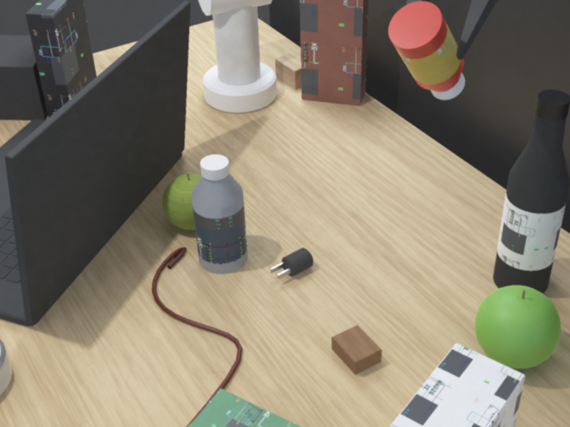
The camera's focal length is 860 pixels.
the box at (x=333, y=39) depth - 1206 millimeters.
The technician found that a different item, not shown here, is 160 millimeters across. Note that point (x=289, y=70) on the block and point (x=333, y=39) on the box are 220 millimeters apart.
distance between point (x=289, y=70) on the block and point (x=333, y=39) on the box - 220 millimeters.
